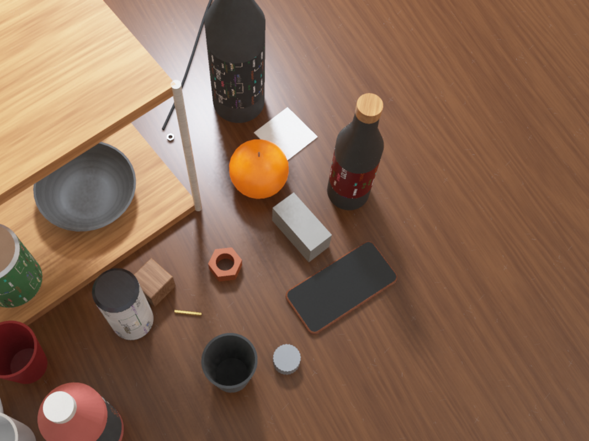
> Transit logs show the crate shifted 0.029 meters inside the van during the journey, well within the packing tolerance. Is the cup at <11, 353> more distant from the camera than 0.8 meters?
Yep
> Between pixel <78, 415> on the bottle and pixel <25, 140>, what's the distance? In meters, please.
About 0.28 meters
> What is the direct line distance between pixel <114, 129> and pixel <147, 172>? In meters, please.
About 0.3 meters
